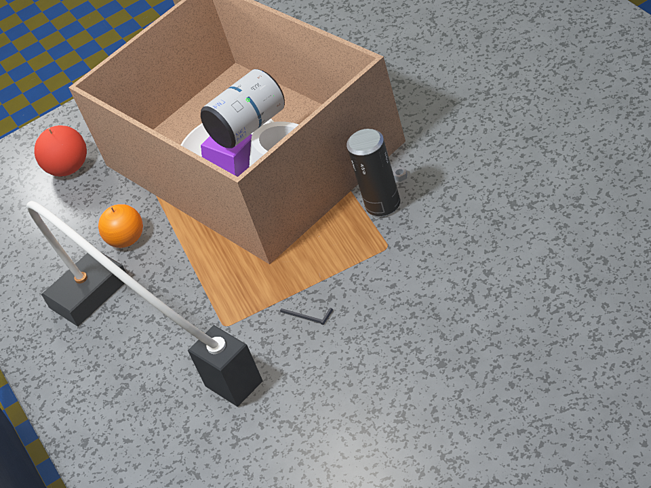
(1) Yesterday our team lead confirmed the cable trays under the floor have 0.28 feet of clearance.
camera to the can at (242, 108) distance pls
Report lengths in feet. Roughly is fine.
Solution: 6 feet
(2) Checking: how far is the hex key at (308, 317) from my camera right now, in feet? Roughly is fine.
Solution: 6 feet
